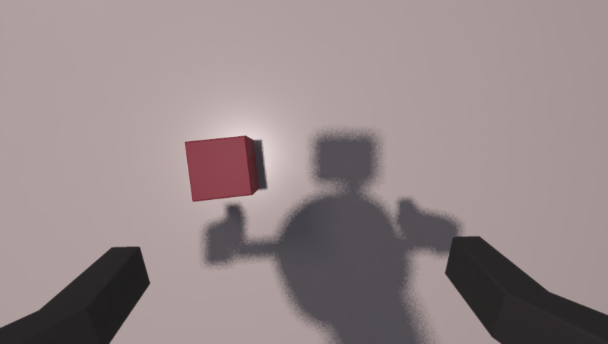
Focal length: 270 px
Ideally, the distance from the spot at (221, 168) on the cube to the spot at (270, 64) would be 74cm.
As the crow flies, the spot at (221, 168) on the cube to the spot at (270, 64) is 7.8cm.
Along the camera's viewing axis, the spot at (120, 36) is 16.7cm out.
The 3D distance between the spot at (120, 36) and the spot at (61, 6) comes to 3.9cm.
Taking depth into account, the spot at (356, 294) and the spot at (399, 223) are 5.7cm apart.
